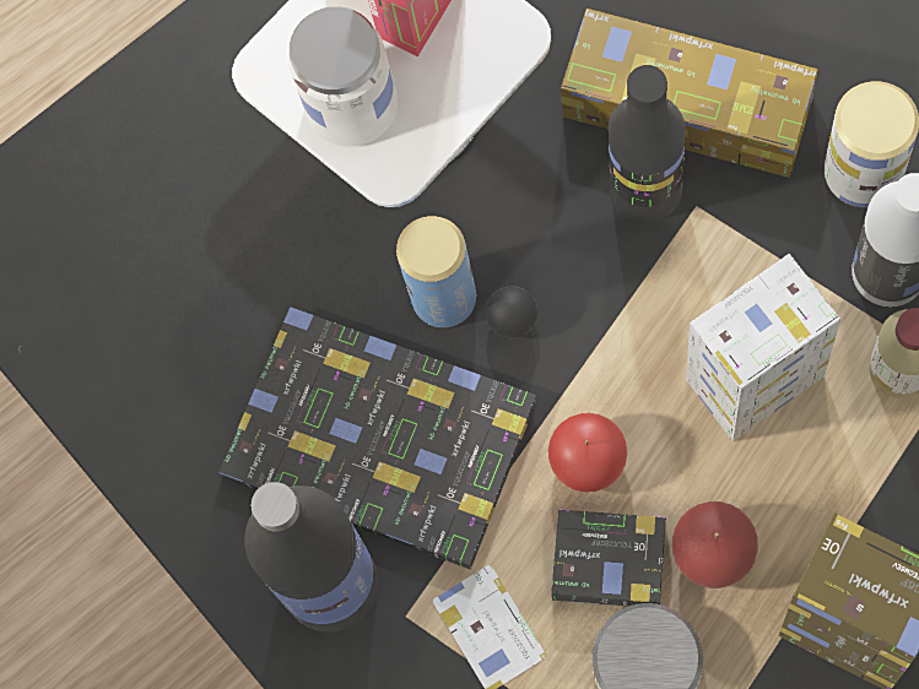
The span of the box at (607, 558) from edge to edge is 8 cm.
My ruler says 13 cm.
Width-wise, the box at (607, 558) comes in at 13 cm.
